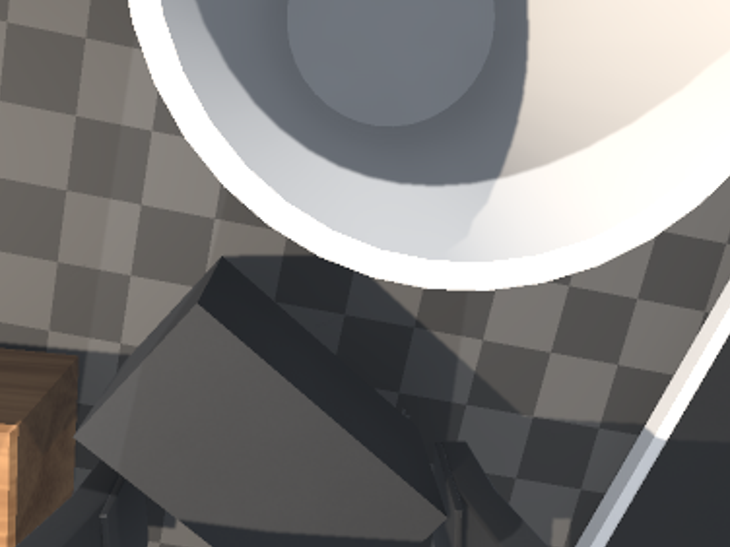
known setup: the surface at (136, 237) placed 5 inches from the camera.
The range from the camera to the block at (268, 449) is 4 inches.
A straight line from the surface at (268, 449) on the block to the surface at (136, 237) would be 2 inches long.
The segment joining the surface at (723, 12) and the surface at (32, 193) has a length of 4 inches.
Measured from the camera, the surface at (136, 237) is 5 inches away.
